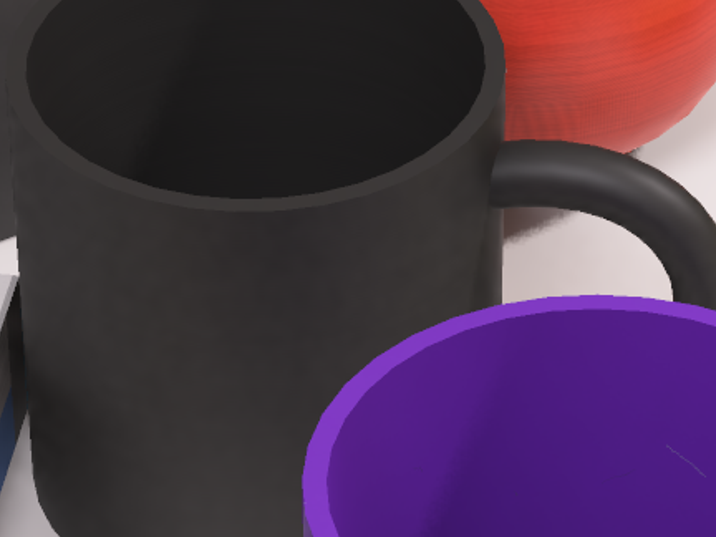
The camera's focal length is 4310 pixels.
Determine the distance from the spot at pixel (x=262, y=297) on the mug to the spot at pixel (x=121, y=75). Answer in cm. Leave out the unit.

6.7

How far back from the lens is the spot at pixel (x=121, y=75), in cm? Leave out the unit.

66.9

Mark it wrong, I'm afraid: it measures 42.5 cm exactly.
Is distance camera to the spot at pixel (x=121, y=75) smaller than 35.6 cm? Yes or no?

No.

